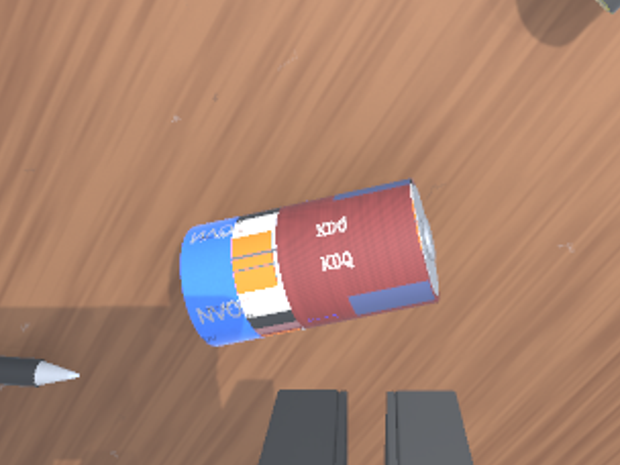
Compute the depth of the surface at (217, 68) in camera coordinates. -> 17.9 cm
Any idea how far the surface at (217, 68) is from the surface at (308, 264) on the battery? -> 5.5 cm
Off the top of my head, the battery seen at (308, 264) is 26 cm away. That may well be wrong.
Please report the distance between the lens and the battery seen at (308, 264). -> 17.1 cm
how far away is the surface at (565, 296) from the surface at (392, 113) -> 7.9 cm
